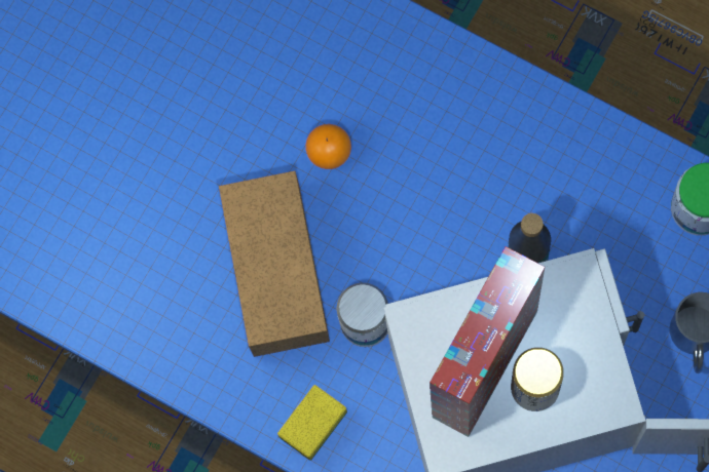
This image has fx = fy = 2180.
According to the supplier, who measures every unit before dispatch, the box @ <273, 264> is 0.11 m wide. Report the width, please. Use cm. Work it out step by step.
Physical size ≈ 11.0 cm (your figure)
Answer: 11.0 cm
